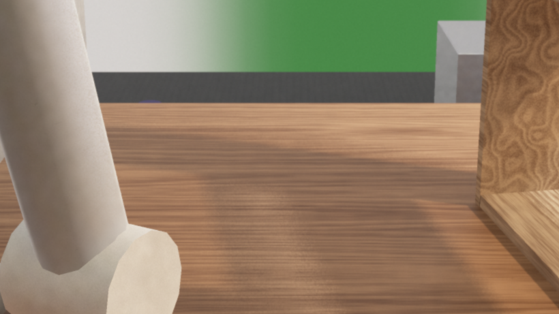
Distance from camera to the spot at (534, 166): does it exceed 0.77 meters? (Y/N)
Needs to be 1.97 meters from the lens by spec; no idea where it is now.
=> Y.
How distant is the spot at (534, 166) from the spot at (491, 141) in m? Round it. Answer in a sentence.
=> They're about 0.06 meters apart.
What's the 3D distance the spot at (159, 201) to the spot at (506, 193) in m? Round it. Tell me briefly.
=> Estimated: 0.36 meters.
